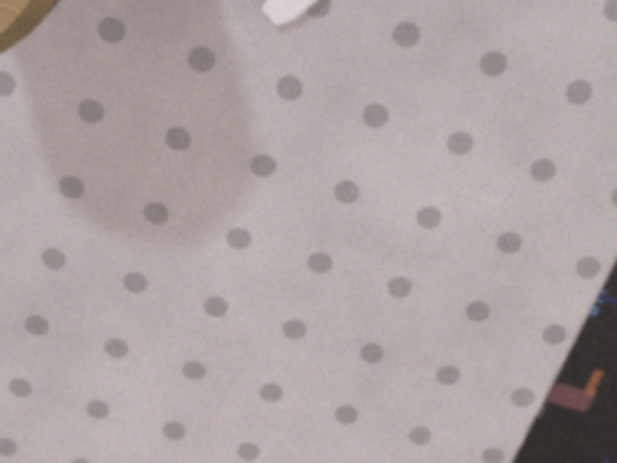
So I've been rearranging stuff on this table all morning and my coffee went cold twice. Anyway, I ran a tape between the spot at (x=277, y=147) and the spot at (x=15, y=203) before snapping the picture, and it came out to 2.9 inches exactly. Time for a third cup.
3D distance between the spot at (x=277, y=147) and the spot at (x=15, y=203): 2.9 inches
